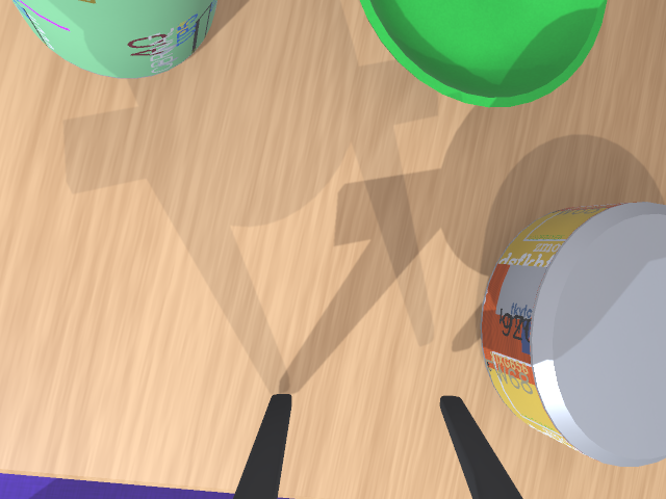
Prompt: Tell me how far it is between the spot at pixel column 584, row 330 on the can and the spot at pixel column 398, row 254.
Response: 61 mm

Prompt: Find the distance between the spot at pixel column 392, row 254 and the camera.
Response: 176 mm

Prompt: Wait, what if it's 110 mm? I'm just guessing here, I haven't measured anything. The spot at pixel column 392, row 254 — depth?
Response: 176 mm

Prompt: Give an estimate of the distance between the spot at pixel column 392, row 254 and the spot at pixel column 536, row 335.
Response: 51 mm

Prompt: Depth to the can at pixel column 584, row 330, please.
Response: 157 mm

